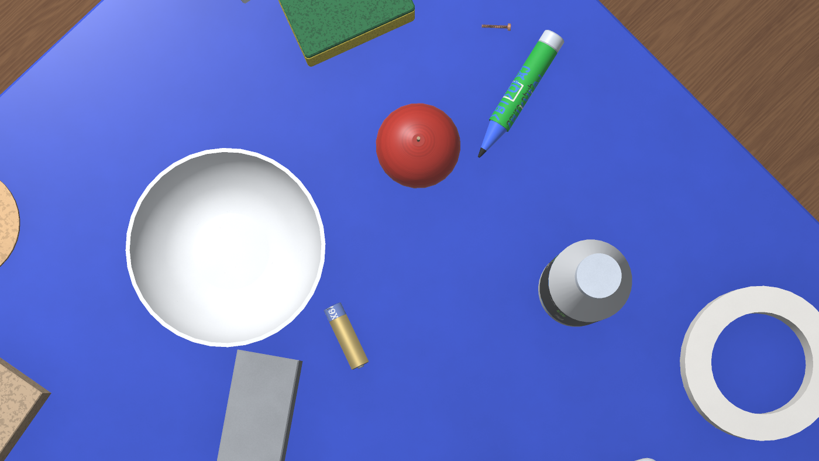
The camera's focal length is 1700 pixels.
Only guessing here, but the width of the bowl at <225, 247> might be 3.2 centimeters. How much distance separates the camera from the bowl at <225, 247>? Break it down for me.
True size ≈ 14.7 cm
Endpoints: (136, 292), (314, 203)
Apparent size = sqrt((314 - 136)^2 + (292 - 203)^2) = 199 px
Depth = focal length * true size / apparent size = 1700 * 14.7 / 199 = 125.6 cm
